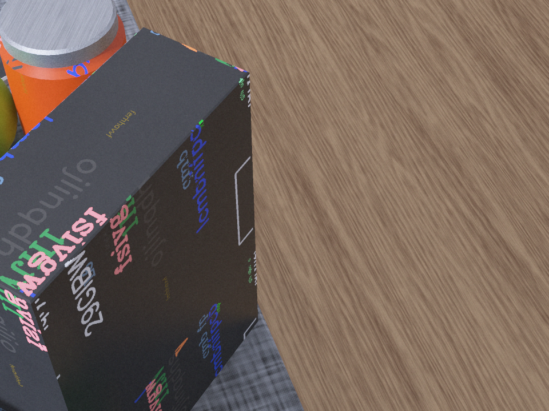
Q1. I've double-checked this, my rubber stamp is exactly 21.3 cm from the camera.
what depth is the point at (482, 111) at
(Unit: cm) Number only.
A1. 178.7

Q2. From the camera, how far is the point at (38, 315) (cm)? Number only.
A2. 38.4

